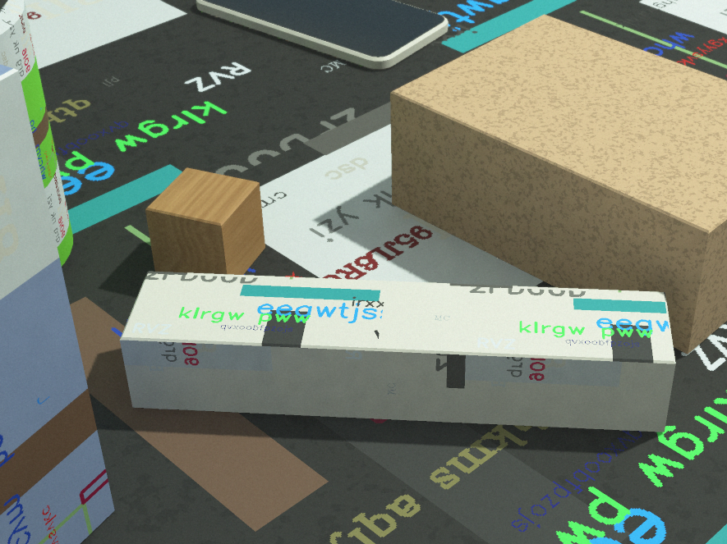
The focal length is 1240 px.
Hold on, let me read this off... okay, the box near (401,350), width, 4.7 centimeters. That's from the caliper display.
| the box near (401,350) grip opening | 4.7 centimeters |
